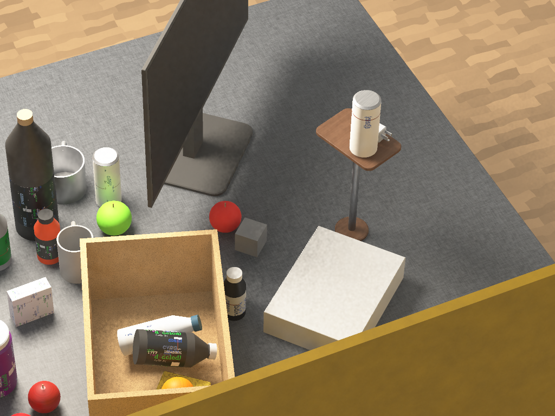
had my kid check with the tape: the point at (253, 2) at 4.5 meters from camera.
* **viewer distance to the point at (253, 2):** 4.5 meters
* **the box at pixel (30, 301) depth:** 3 meters
